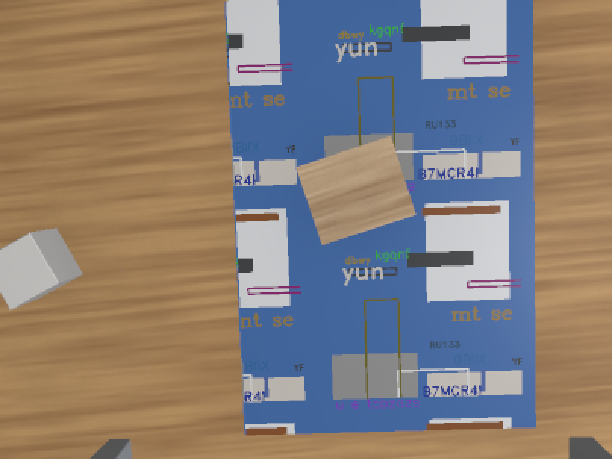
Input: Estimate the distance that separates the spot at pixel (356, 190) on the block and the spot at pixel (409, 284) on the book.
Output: 7.6 cm
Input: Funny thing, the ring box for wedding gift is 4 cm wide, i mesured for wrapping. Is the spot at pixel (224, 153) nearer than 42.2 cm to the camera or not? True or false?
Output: True
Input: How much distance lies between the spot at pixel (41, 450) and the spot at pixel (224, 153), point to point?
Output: 19.1 cm
